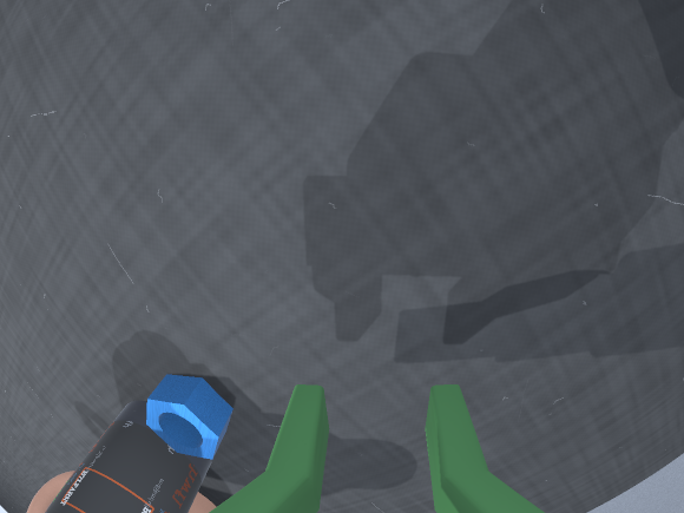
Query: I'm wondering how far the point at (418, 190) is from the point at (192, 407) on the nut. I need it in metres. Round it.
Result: Somewhere around 0.11 metres.
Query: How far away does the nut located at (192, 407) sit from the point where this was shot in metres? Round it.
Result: 0.12 metres.
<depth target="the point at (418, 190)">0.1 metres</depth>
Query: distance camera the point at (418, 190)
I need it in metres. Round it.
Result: You said it's 0.1 metres.
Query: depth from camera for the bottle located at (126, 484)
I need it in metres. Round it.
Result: It's 0.11 metres away.
